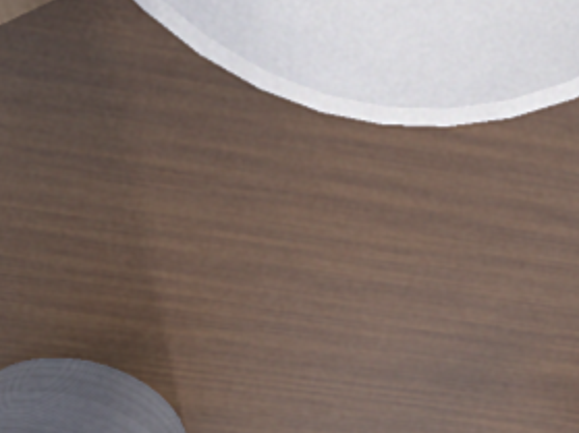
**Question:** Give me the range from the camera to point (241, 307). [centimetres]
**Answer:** About 15.9 centimetres.

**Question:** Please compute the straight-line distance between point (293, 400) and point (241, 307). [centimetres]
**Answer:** About 3.3 centimetres.

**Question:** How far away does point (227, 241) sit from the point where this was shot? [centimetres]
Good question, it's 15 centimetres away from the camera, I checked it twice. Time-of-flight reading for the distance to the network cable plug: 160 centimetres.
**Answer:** 15 centimetres.

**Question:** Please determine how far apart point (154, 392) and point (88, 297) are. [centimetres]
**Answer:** About 3.2 centimetres.

